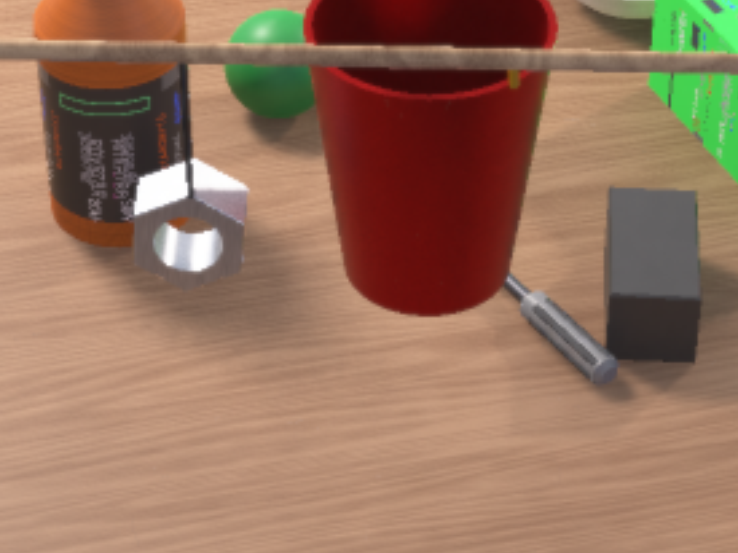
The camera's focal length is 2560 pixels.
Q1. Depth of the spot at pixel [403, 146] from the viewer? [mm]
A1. 858

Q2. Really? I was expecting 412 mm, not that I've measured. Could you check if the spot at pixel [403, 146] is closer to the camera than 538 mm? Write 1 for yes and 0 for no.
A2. 0

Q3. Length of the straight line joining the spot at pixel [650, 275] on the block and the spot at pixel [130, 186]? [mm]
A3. 240

